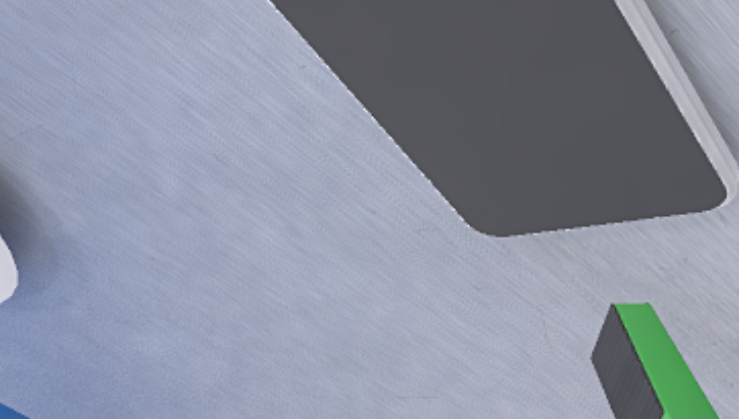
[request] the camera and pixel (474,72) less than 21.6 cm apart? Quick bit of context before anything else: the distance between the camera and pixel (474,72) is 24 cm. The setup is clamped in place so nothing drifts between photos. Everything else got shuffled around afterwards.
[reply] no
